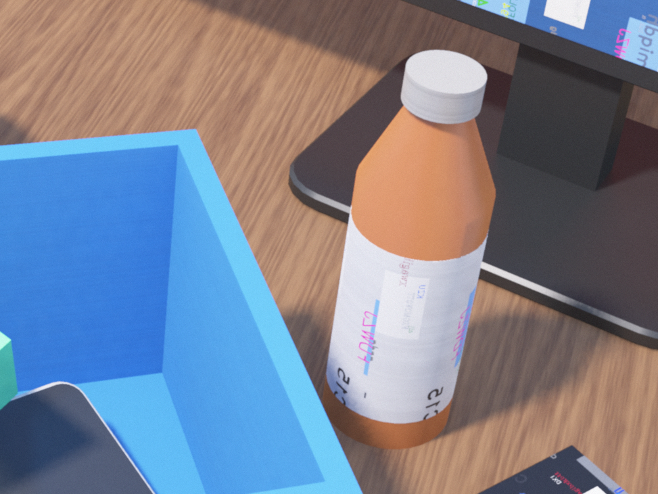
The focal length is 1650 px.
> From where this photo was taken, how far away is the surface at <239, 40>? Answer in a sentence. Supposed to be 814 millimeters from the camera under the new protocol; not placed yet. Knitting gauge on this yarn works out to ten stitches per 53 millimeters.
The surface at <239, 40> is at a depth of 931 millimeters.
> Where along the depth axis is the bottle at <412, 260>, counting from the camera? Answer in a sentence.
The camera depth at the bottle at <412, 260> is 623 millimeters.
